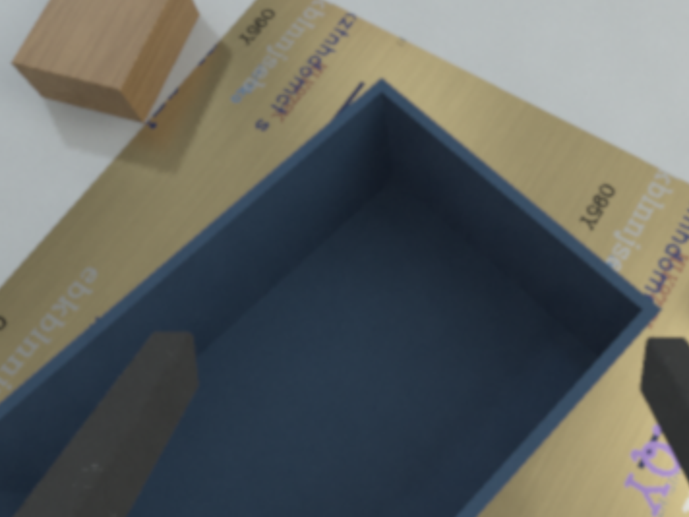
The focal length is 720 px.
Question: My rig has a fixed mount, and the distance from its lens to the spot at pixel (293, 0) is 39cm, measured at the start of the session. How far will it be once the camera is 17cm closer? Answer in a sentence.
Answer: Going by the figure you gave, it's 22cm.

